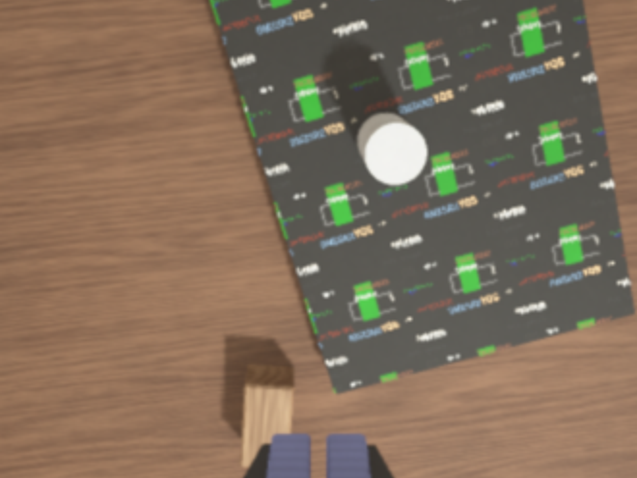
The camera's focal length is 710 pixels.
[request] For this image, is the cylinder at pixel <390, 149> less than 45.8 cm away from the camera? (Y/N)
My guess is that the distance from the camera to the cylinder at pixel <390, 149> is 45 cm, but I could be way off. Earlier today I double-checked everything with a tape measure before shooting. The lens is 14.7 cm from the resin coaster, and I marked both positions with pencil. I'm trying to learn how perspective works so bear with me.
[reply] Y
